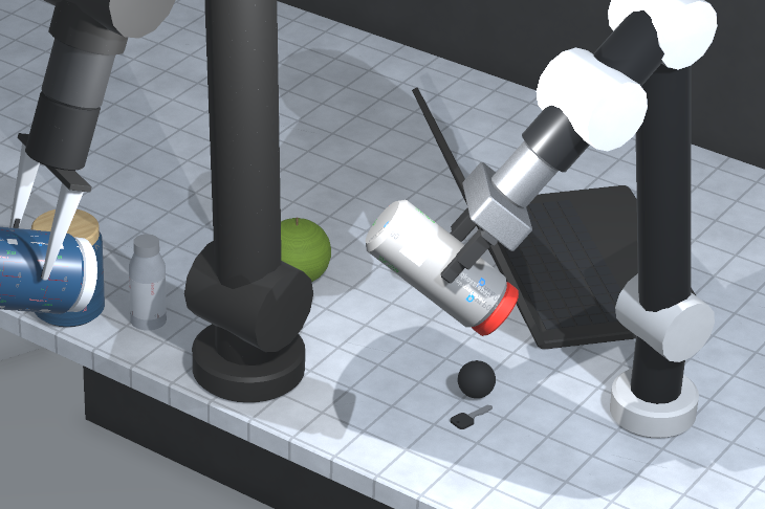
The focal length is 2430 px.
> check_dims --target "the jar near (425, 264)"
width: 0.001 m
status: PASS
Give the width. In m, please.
It looks closer to 0.06 m, so I'd double-check that 0.001 m.

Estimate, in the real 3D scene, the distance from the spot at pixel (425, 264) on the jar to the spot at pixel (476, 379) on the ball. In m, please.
0.37 m

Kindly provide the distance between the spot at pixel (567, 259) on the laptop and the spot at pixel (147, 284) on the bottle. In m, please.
0.52 m

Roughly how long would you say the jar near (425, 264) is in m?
0.16 m

